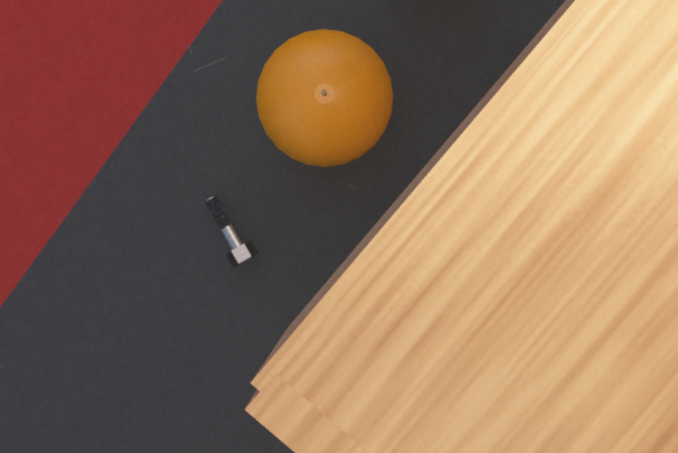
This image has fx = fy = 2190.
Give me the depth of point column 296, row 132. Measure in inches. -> About 40.7 inches
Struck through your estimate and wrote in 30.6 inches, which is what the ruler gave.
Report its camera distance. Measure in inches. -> 30.6 inches
